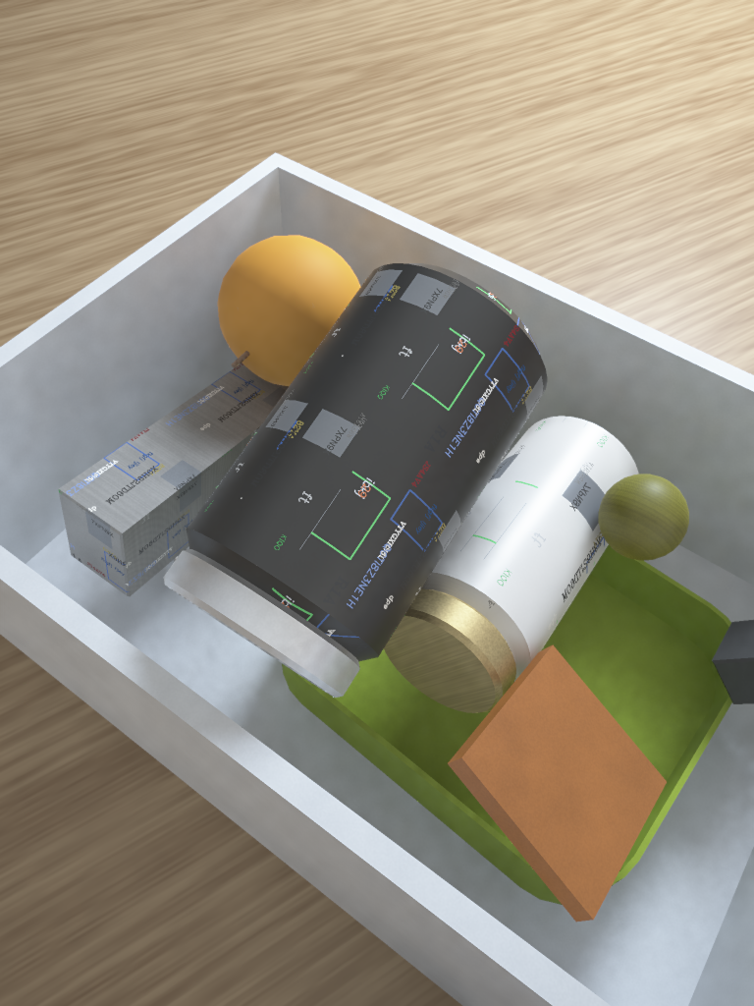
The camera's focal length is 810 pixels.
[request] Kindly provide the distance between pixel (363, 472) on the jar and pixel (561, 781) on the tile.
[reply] 5 inches
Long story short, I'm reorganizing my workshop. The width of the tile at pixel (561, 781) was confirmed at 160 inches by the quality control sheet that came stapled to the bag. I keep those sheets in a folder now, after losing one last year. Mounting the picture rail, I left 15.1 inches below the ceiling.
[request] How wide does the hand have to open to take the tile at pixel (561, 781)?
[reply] I think there's been a mix-up: it looks like 2.7 inches, not 160 inches.
